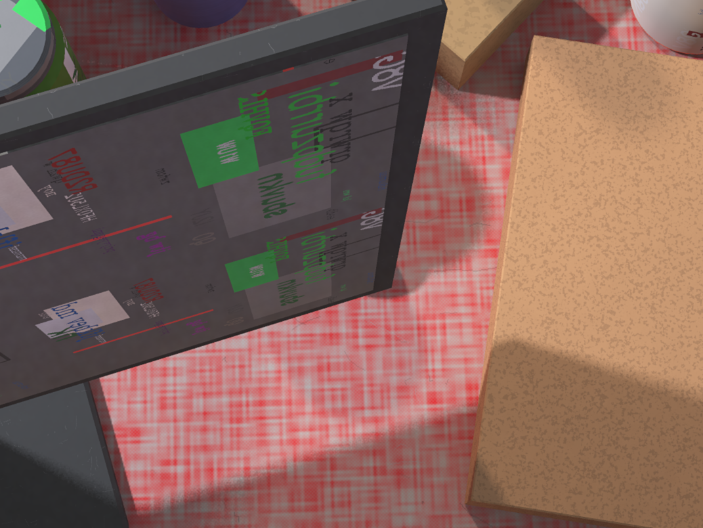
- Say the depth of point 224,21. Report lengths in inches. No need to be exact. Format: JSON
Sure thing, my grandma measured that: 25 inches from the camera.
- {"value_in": 25}
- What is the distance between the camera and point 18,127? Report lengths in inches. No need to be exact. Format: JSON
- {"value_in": 10}
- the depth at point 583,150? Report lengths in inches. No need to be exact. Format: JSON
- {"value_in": 23}
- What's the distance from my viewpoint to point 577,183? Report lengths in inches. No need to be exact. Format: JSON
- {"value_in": 23}
